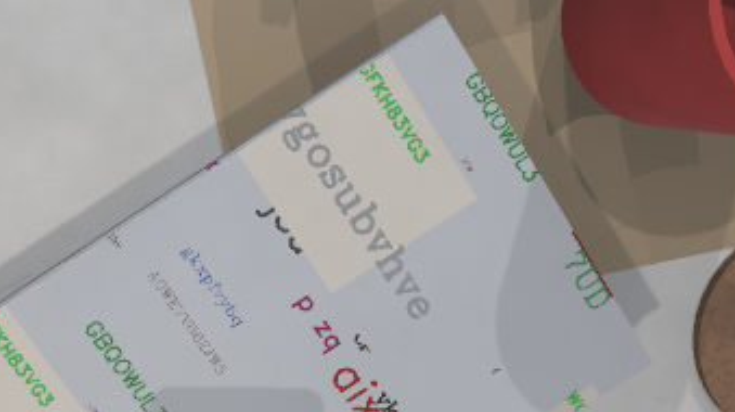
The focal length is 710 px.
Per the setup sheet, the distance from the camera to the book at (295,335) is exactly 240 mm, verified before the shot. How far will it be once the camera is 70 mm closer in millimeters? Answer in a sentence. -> Going by the figure you gave, it's 170 mm.
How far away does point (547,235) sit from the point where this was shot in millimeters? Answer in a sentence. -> The depth is 246 mm.
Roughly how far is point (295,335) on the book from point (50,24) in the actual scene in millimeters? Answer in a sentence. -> It comes to 134 mm.
